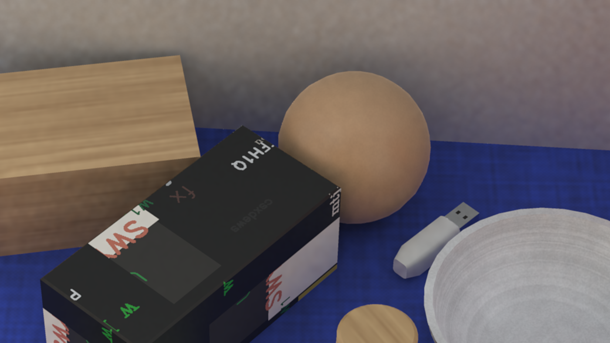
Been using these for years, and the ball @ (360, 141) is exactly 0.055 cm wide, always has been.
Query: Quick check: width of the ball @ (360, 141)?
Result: I think there's been a mix-up: it looks like 0.055 metres, not 0.055 cm.
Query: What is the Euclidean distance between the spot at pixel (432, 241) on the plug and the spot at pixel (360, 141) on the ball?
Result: 0.049 metres
